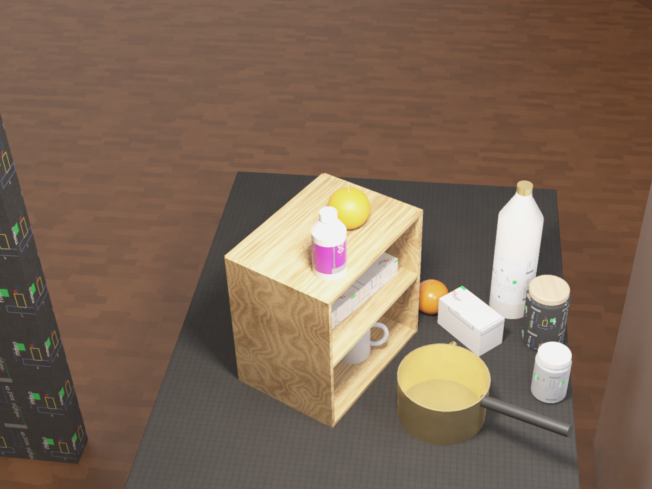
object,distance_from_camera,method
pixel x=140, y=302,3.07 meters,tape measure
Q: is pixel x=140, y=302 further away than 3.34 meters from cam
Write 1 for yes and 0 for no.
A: 0
